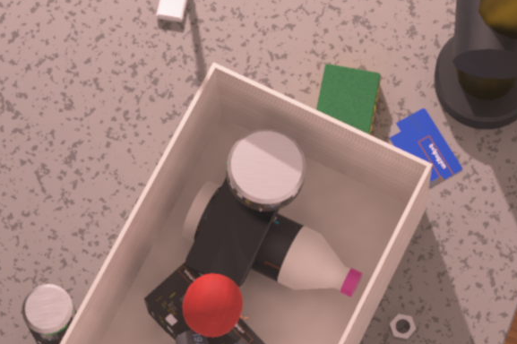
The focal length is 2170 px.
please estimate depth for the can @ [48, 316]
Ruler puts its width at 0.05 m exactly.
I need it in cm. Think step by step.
Physical span ≈ 5.0 cm (from the question)
Endpoints: (22, 304), (67, 329)
Span in pixels = √((67 − 22)² + (329 − 304)²) = 51 px
Distance = focal length × physical span ÷ span in pixels = 2170 × 5.0 ÷ 51 = 212.7 cm
